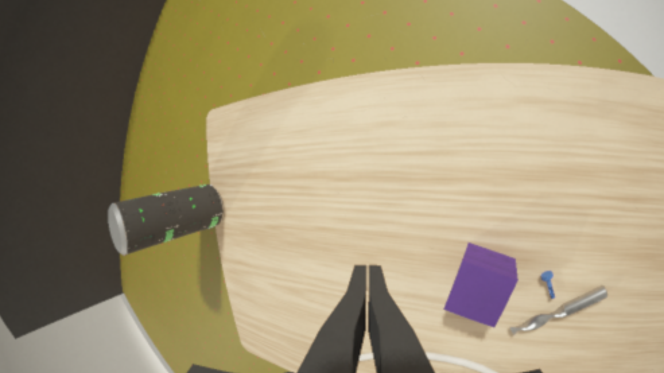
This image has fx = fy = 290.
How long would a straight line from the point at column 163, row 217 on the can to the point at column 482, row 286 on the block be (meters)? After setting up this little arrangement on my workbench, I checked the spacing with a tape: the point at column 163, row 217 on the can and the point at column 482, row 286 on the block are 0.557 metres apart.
0.557 metres
